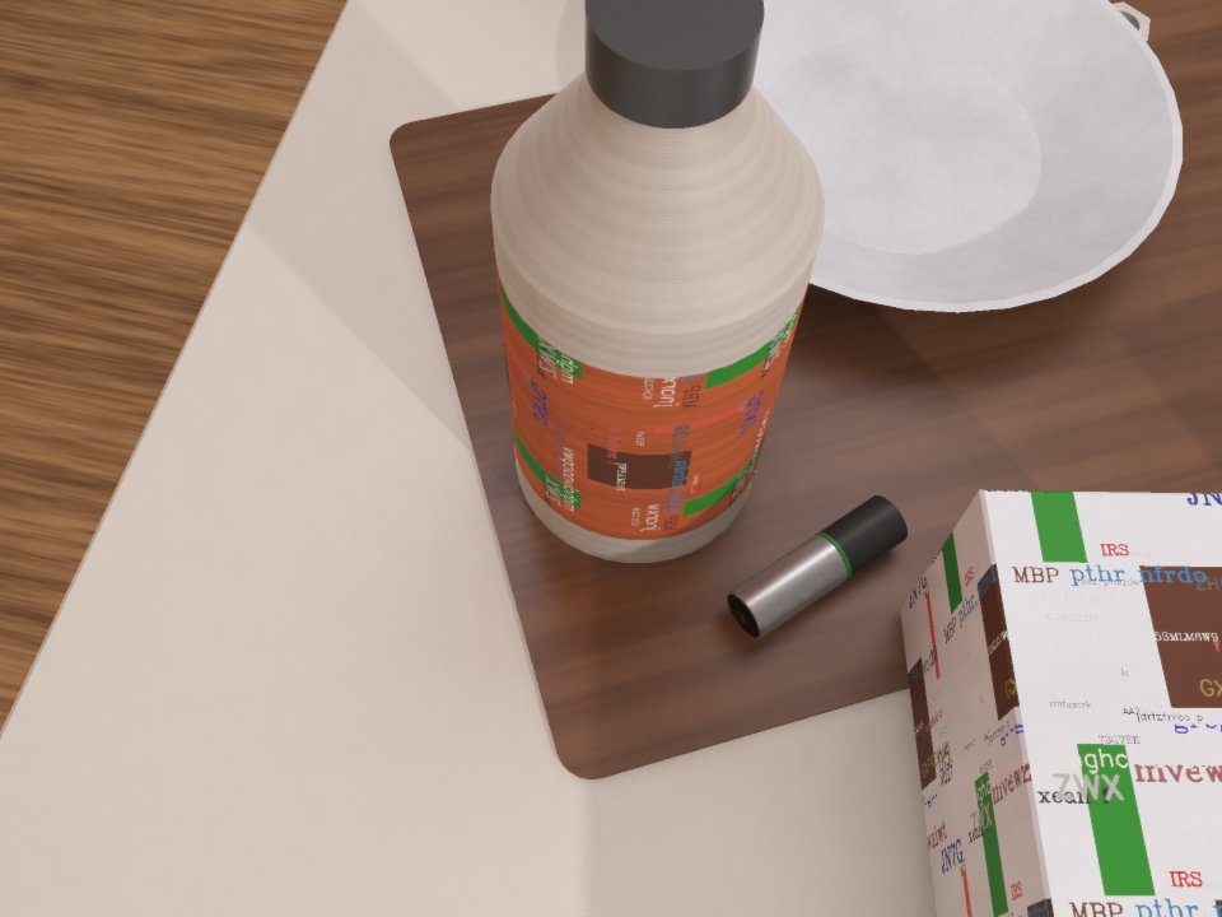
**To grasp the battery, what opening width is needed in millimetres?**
14

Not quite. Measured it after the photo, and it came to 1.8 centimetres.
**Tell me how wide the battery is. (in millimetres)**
18

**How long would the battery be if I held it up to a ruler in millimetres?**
65

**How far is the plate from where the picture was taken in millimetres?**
489

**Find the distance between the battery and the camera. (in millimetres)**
382

